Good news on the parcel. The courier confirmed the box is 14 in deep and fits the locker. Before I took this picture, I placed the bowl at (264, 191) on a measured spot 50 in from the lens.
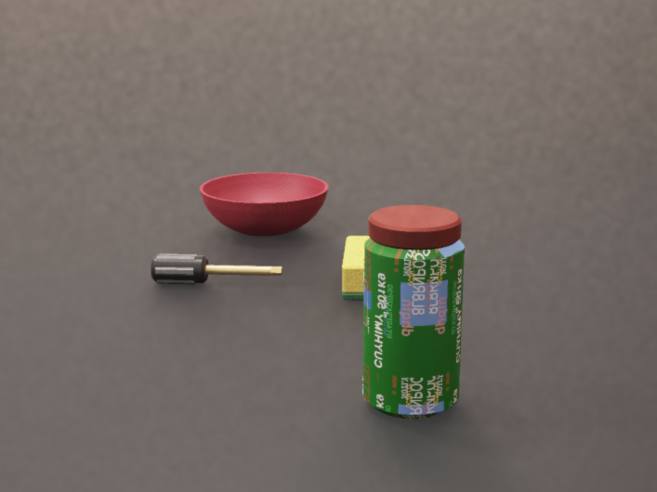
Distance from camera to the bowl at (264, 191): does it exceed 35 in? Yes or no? Yes
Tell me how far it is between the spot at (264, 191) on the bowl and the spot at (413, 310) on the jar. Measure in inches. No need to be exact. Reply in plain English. I get 22 in.
